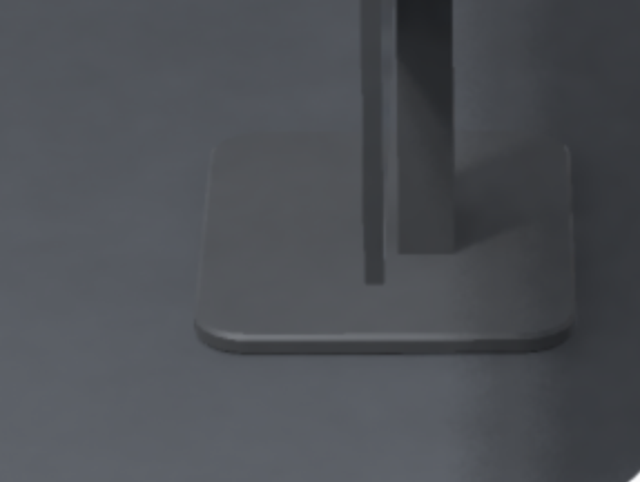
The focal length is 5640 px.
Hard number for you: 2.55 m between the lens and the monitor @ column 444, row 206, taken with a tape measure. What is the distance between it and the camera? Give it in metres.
2.55 m.
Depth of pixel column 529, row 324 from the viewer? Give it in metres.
Roughly 2.49 m.
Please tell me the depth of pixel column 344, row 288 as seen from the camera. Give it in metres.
Roughly 2.53 m.
